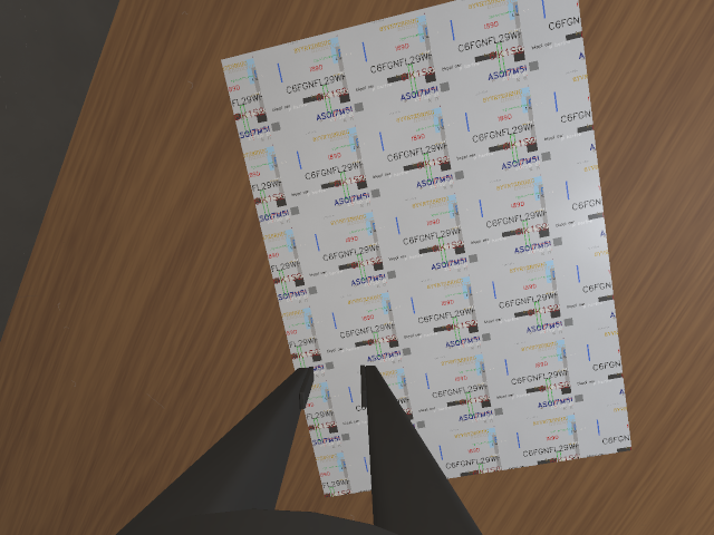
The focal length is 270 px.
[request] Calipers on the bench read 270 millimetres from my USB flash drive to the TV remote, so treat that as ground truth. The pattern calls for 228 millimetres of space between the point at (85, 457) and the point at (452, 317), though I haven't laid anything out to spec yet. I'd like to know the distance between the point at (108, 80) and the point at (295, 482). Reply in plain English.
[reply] Around 291 millimetres.
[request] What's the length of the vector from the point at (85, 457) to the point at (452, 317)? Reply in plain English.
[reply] Straight line: 280 millimetres.
